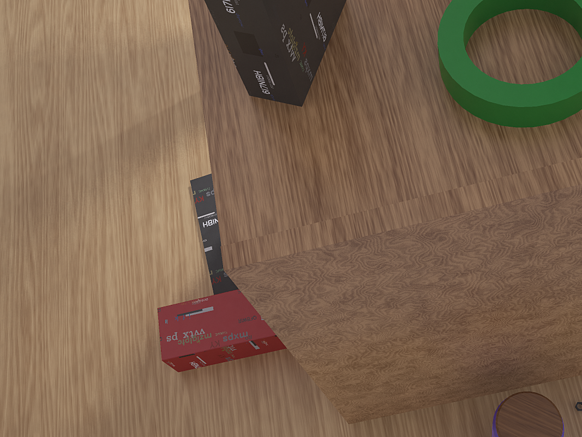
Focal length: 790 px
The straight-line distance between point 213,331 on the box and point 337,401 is 0.21 meters.
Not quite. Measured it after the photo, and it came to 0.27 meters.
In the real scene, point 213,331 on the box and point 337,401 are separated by 0.27 meters, point to point.
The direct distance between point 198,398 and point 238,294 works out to 0.19 meters.
